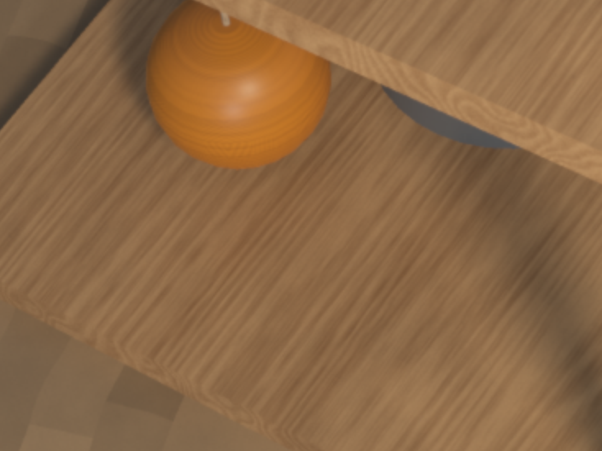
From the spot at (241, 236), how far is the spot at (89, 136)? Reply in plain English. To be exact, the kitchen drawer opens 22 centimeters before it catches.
Approximately 7.2 centimeters.
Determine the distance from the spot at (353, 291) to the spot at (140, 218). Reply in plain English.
I'd say 8.1 centimeters.
